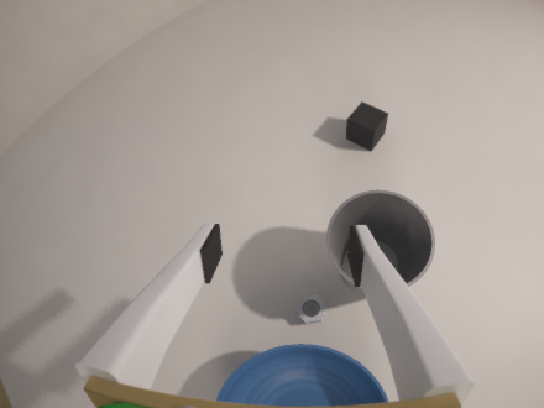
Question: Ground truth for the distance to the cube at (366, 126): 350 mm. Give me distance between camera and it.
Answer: 350 mm

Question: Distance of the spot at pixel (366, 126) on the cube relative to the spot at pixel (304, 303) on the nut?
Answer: 210 mm

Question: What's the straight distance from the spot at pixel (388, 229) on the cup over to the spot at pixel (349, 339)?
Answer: 114 mm

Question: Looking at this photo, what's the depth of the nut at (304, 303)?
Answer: 292 mm

